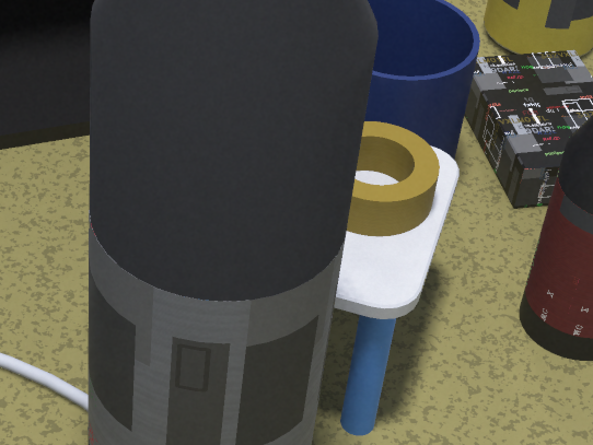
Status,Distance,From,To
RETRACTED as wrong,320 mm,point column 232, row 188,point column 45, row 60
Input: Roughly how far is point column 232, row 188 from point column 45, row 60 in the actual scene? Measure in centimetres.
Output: 39
